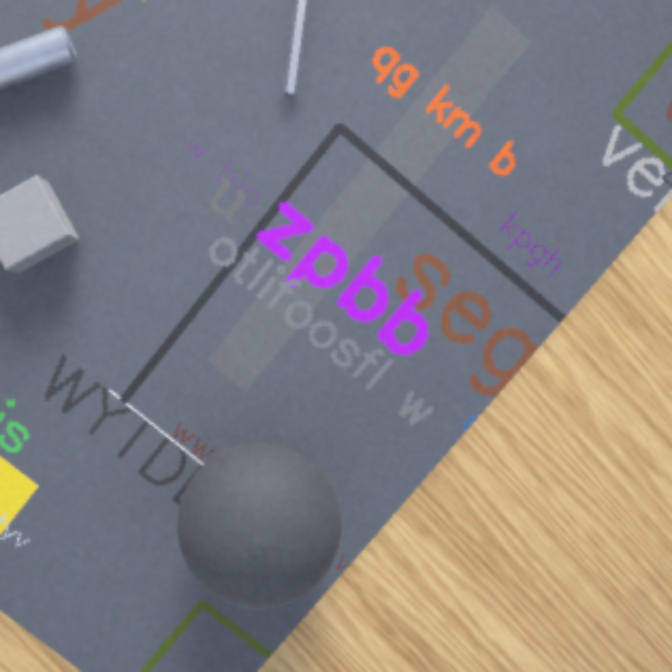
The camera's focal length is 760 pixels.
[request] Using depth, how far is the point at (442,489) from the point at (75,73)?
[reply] 202mm
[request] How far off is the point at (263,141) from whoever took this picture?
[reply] 281mm
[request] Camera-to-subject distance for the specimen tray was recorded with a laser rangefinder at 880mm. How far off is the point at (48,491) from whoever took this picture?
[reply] 275mm
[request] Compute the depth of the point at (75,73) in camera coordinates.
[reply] 274mm
